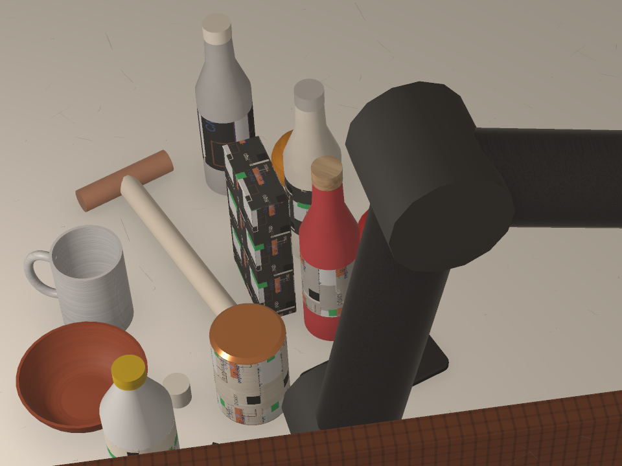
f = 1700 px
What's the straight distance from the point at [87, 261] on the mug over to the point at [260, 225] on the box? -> 21.9cm
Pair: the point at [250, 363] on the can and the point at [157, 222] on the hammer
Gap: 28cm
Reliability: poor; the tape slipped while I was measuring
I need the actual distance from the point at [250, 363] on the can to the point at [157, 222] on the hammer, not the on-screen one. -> 28.8cm
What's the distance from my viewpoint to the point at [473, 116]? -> 196cm
